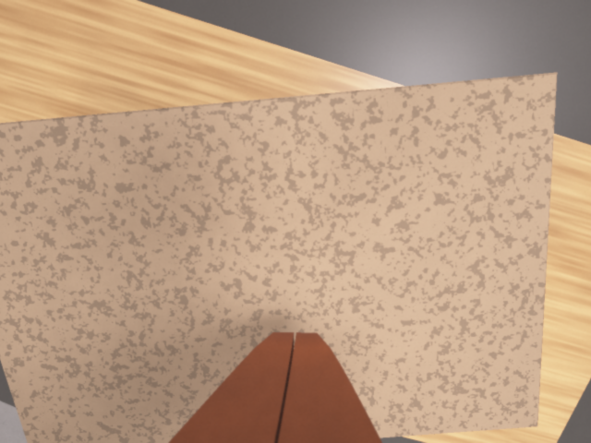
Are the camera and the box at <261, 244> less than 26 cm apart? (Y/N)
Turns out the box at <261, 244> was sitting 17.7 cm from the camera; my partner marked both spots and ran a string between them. Y
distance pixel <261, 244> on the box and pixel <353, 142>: 6.3 cm
